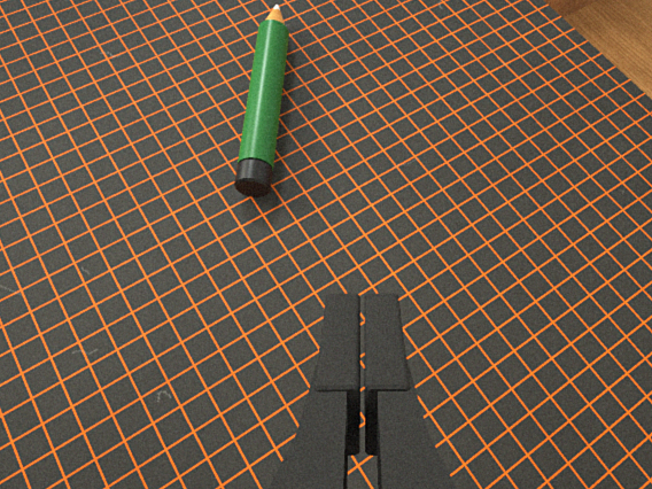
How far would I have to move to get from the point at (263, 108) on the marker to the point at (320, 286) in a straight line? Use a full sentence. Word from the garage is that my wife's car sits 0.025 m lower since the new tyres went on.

The vector from the point at (263, 108) on the marker to the point at (320, 286) has a length of 0.088 m.

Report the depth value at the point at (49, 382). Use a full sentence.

Seen from the camera, the point at (49, 382) lies at a depth of 0.202 m.

